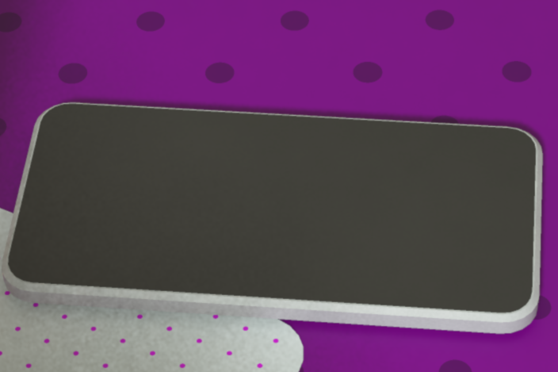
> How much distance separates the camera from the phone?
56.8 cm
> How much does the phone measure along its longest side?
14.7 cm
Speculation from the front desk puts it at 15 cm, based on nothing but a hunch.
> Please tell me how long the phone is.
14.7 cm
